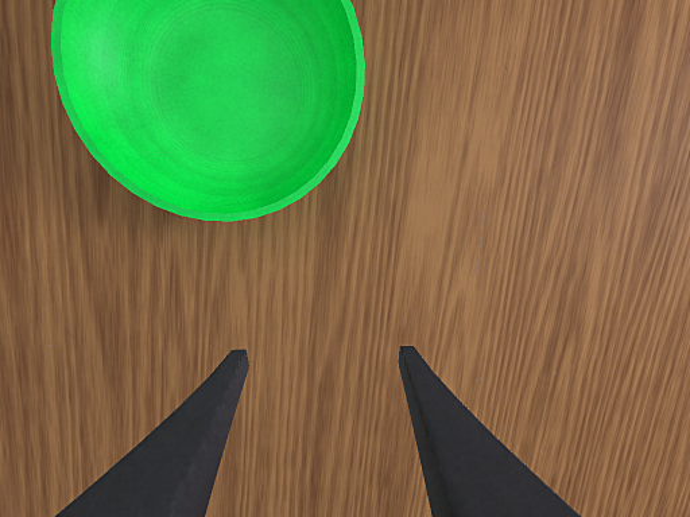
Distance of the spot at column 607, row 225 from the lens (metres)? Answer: The camera is 0.161 meters from the spot at column 607, row 225.
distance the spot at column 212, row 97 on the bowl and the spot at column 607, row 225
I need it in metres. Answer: Approximately 0.191 meters.
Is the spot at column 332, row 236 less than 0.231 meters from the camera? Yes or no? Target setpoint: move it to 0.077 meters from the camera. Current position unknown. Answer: yes
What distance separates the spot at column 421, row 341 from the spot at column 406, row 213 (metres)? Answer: Straight line: 0.064 meters.
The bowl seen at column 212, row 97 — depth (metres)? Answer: Depth: 0.135 meters.
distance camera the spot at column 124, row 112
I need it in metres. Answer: Its depth is about 0.128 meters.
